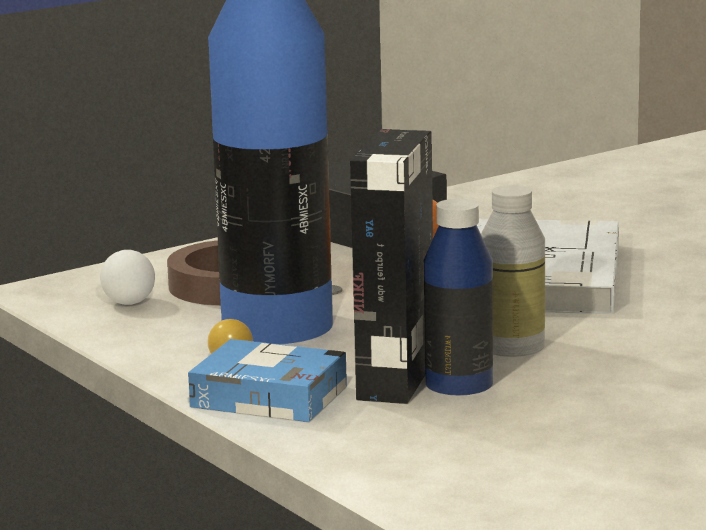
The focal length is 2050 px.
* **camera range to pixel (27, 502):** 2.89m.
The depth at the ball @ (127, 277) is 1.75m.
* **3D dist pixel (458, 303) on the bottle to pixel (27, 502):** 1.66m.
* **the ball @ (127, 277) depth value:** 1.75m.
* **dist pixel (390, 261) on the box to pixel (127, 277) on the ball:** 0.33m.
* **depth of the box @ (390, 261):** 1.51m.
